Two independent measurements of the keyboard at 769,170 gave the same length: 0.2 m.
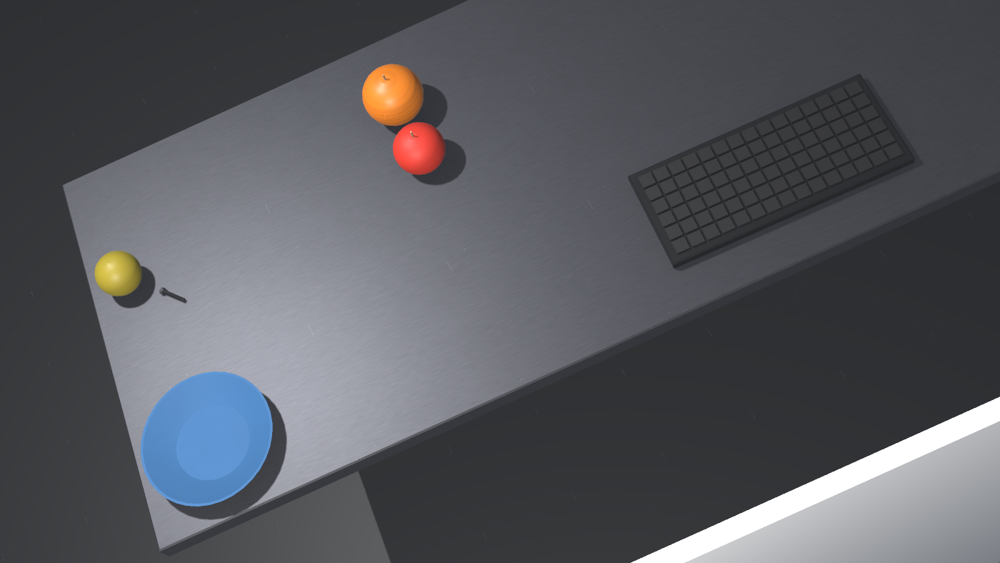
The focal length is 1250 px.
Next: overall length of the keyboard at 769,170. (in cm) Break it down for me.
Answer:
True size ≈ 20.0 cm (given)
There's nothing to calculate: the length is 20.0 cm.
